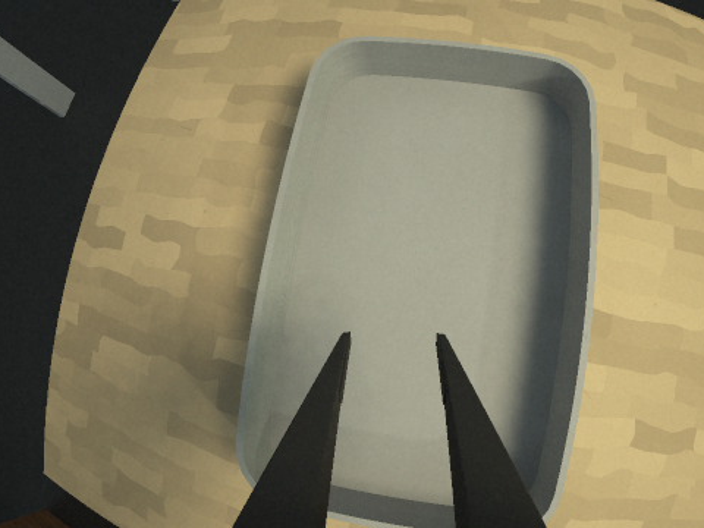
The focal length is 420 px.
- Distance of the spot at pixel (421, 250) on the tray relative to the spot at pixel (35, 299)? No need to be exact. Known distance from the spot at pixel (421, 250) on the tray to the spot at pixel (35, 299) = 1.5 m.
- 1.5 m
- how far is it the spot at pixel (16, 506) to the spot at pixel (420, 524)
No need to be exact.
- 1.84 m
